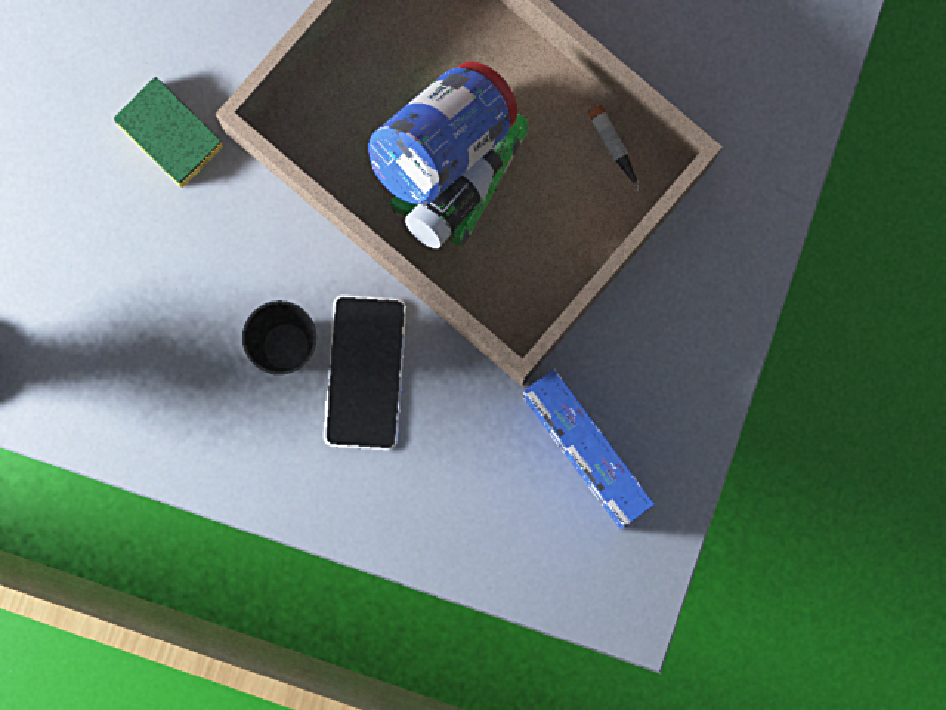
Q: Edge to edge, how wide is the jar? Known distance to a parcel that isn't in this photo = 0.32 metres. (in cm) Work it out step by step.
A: Depth ≈ 288.9 cm
Endpoints: (416, 99), (471, 164)
Size in the image = sqrt((471 - 416)^2 + (164 - 99)^2) = 85 px
Focal length ≈ 2990 px
True size = depth * size in the image / focal length = 288.9 * 85 / 2990 = 8.2 cm
